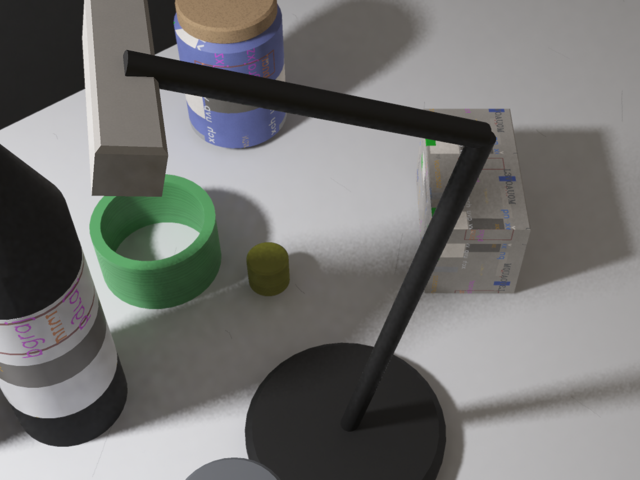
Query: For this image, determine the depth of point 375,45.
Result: Roughly 34.1 inches.
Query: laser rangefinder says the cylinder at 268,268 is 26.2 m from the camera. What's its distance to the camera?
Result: 26.2 m can't be right. It looks like about 26.2 inches.
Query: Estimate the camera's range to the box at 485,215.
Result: Roughly 24.9 inches.
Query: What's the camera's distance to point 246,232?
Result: Roughly 28.5 inches.
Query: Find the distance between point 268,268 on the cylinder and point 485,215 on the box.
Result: Roughly 6.3 inches.
